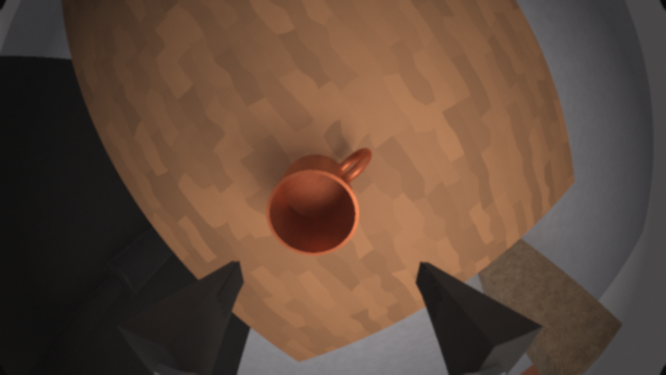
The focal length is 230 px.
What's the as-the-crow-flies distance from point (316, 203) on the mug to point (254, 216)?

Measured point to point, point (316, 203) on the mug and point (254, 216) are 87 millimetres apart.

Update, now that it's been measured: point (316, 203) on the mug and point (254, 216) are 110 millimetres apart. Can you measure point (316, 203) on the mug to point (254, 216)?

The straight-line distance between point (316, 203) on the mug and point (254, 216) is 110 millimetres.

